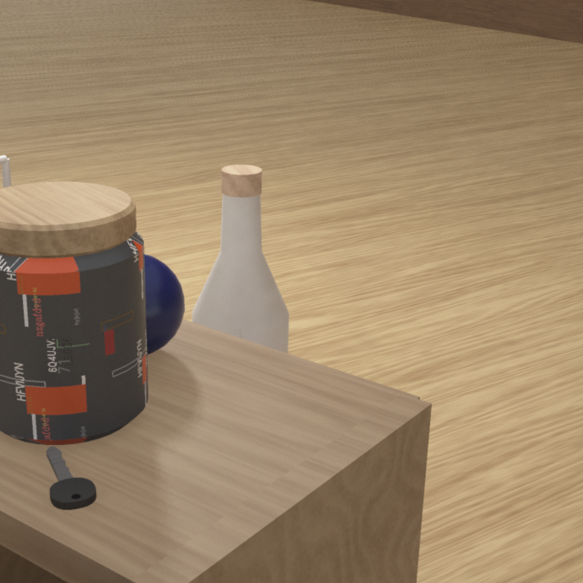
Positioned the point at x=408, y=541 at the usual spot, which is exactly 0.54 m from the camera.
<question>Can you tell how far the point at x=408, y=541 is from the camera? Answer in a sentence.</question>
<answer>The point at x=408, y=541 sits 0.54 m from the camera.</answer>
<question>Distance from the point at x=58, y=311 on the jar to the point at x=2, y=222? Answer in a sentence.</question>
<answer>Measured point to point, the point at x=58, y=311 on the jar and the point at x=2, y=222 are 0.045 m apart.</answer>
